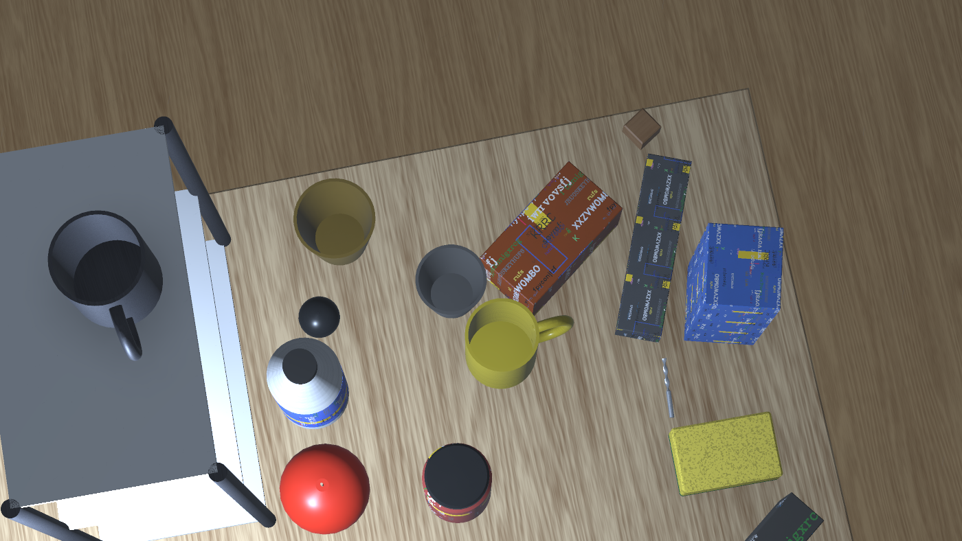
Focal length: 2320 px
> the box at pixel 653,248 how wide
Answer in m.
0.04 m
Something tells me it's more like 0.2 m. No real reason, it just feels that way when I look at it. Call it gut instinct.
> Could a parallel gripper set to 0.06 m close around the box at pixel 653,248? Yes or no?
yes
